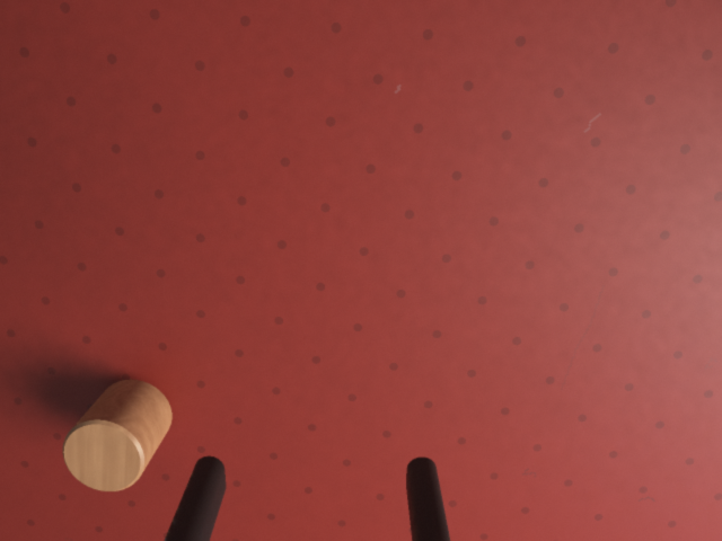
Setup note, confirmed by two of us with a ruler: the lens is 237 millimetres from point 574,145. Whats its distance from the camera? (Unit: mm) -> 237 millimetres
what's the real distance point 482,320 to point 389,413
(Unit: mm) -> 59 millimetres
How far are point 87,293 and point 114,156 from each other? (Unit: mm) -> 62 millimetres
